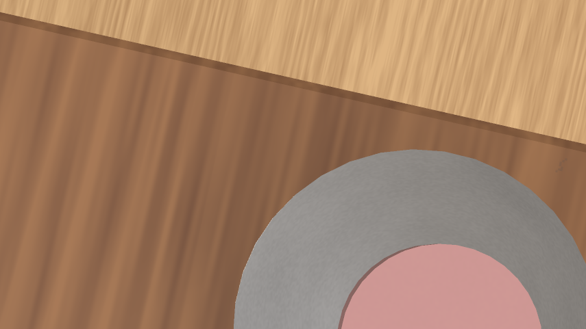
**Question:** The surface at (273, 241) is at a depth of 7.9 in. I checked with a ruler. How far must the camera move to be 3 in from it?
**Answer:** 4.9 in.

